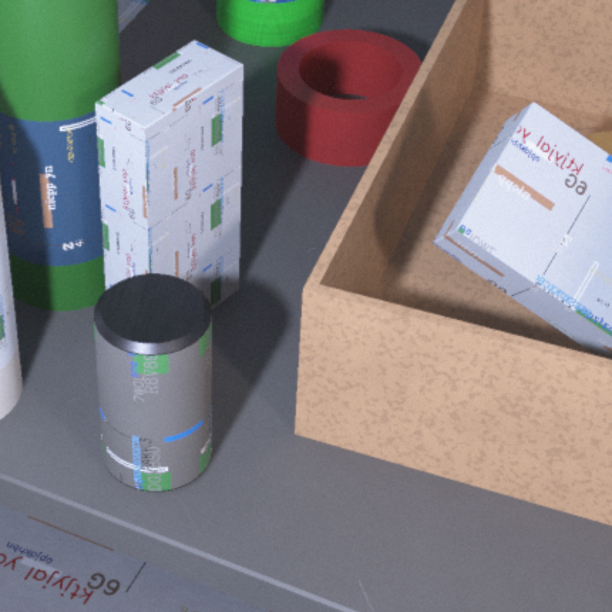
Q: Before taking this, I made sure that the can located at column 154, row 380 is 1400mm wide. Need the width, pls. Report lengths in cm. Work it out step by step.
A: 1400mm can't be right, so I'll go by the picture.
Depth: about 91.4 cm
Endpoints: (98, 382), (211, 382)
Span in the image = 211 - 98 = 113 px
Focal length: about 1610 px
Actual span = depth * span in the image / focal length = 91.4 * 113 / 1610 = 6.4 cm
